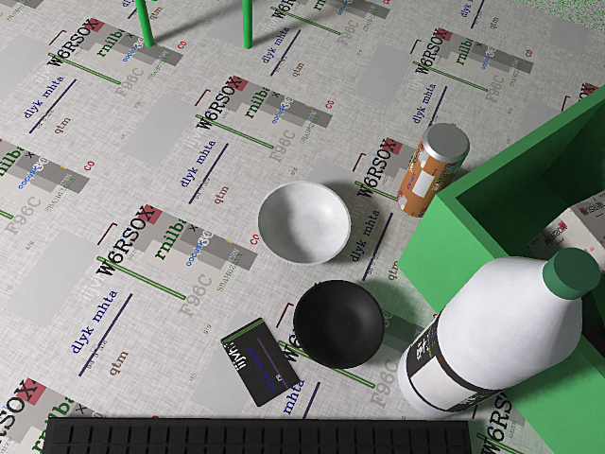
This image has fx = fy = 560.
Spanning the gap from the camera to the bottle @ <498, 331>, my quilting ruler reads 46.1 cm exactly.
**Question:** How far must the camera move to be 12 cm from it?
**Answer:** 34.1 cm

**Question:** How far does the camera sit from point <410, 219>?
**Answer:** Approx. 83 cm

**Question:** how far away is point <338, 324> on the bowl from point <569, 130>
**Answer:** Approx. 38.9 cm

